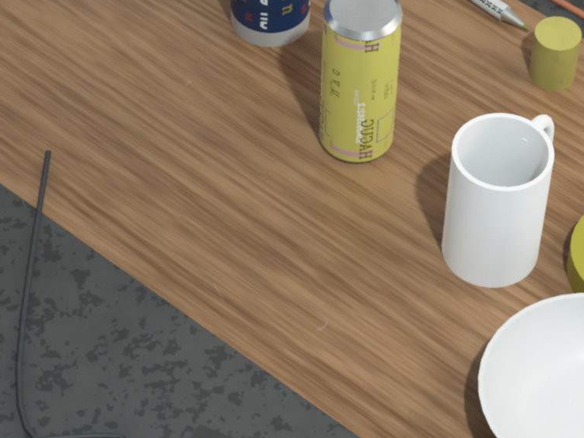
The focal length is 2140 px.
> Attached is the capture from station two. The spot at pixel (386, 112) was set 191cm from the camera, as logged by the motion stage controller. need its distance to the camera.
191cm.
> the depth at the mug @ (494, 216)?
179cm.
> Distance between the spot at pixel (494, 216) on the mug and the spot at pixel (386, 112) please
17cm.
